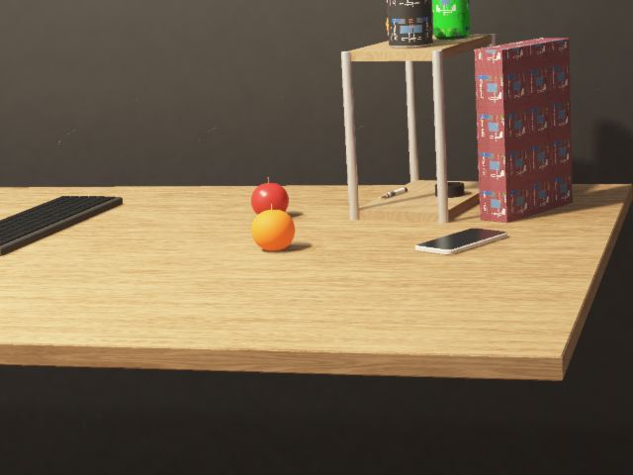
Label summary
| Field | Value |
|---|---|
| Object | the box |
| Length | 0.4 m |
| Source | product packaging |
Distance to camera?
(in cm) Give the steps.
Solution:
Physical size: about 40.0 cm, as given
Endpoints: (521, 42), (525, 217)
Size in pixels = sqrt((525 - 521)^2 + (217 - 42)^2) = 175 px
Focal length: about 1540 px
Distance = focal length * physical size / size in pixels = 1540 * 40.0 / 175 = 352.0 cm
